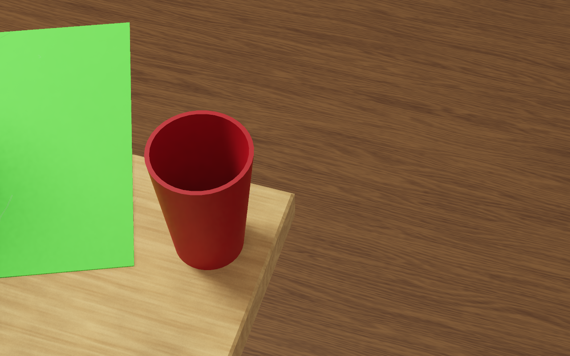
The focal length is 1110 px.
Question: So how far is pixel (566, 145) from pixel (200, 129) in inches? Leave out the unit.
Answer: 40.5

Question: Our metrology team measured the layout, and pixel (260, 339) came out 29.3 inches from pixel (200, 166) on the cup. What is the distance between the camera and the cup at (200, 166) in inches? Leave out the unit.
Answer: 29.1

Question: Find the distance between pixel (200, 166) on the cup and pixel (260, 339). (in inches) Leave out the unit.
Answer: 29.3

